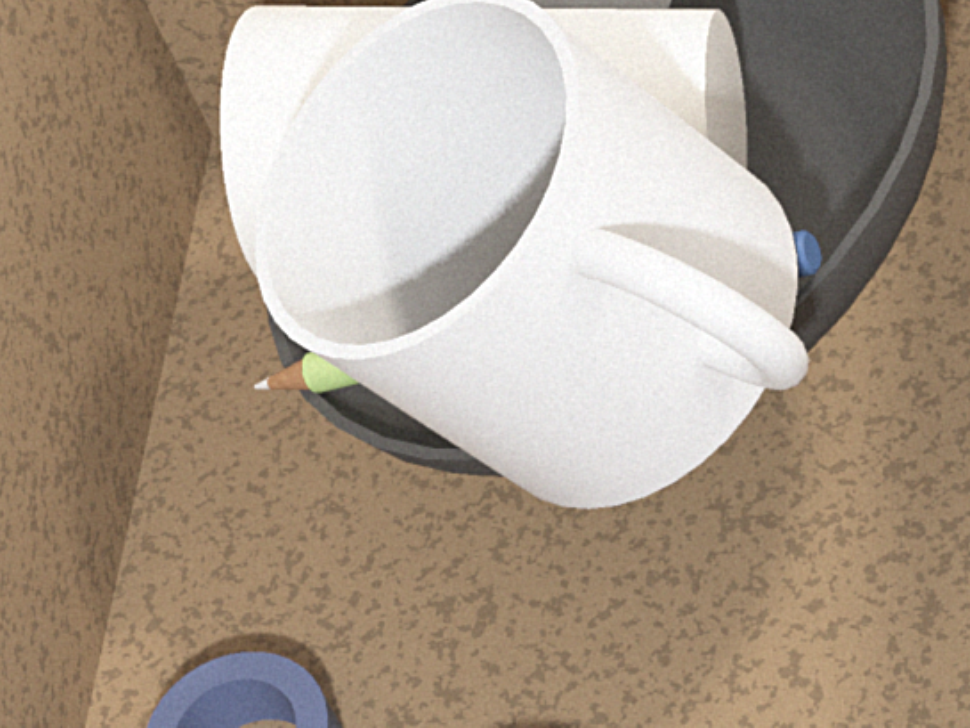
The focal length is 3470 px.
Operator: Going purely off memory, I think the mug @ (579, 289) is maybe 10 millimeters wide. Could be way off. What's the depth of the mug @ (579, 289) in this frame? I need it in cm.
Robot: 68.5 cm
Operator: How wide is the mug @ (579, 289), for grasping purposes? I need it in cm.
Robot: 11.3 cm
